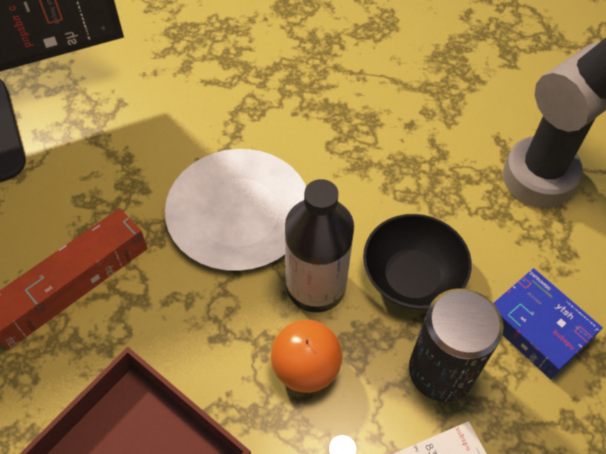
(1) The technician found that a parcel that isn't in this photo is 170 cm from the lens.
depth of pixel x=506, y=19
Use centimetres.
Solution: 99.5 cm
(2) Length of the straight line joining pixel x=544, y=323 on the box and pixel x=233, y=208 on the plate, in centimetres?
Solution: 35.5 cm
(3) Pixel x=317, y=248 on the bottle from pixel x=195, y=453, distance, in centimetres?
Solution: 22.7 cm
